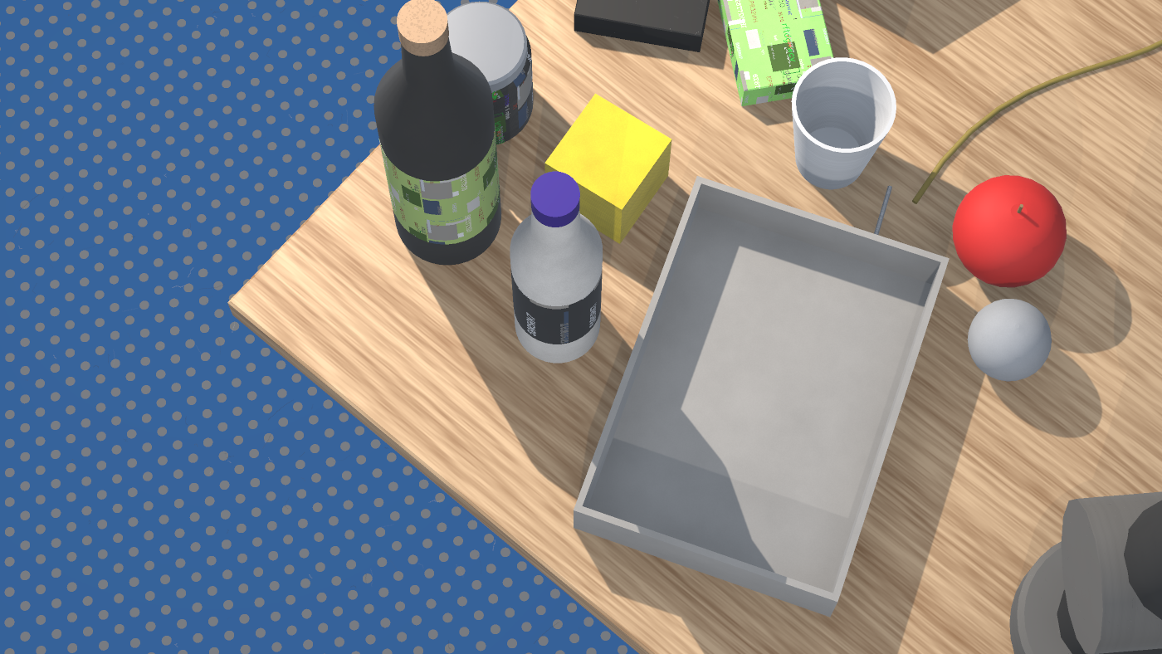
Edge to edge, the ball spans 0.06m.
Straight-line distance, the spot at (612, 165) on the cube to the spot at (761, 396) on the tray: 0.19m.
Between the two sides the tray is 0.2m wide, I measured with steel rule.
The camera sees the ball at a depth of 1.66m.
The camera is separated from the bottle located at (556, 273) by 1.56m.
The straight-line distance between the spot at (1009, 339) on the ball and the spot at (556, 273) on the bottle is 0.35m.
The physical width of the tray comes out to 0.2m.
